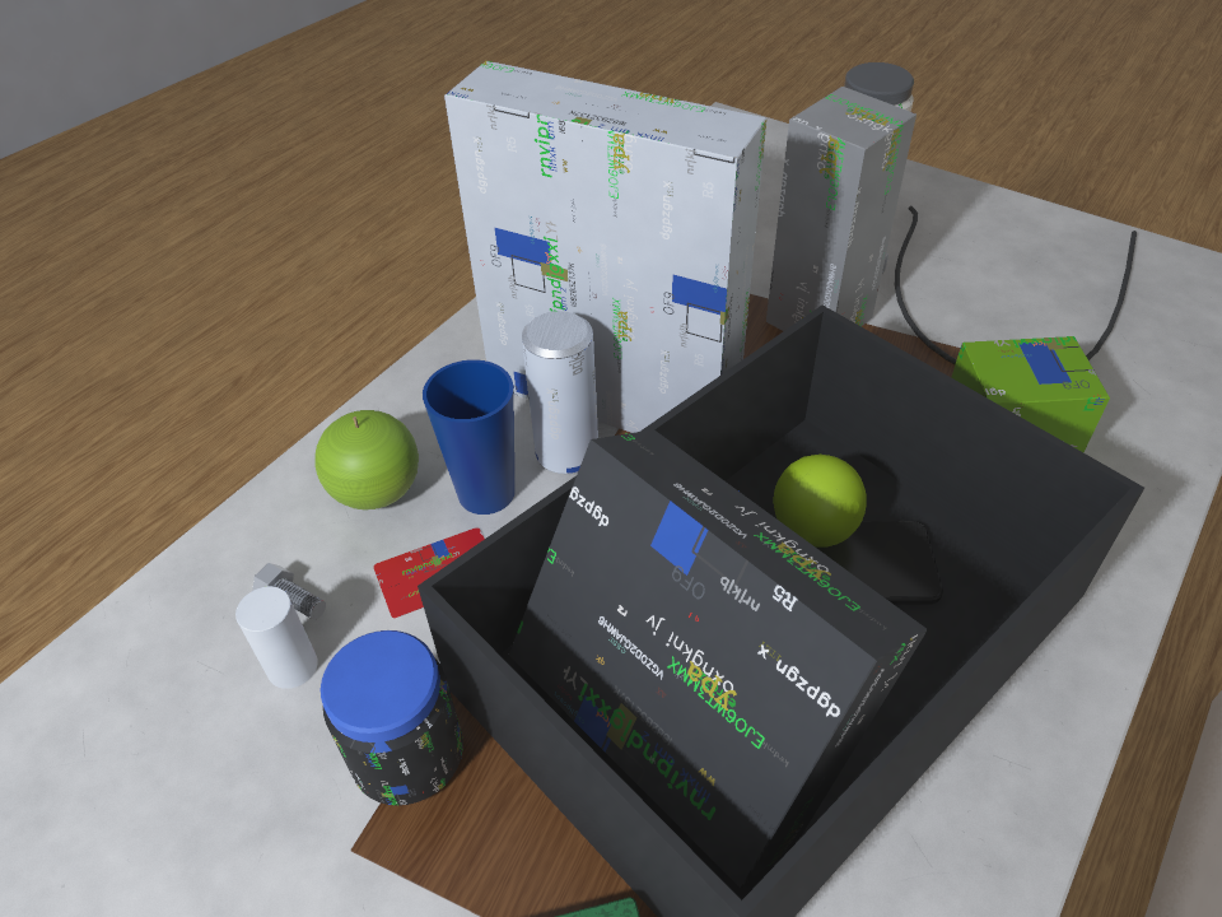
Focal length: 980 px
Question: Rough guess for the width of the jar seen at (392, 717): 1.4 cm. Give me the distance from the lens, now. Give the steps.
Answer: True size ≈ 7.0 cm
Edge pixels: (336, 744), (448, 691)
Size in pixels = sqrt((448 - 336)^2 + (744 - 691)^2) = 124 px
Distance from the camera = focal length * true size / size in pixels = 980 * 7.0 / 124 = 55.3 cm
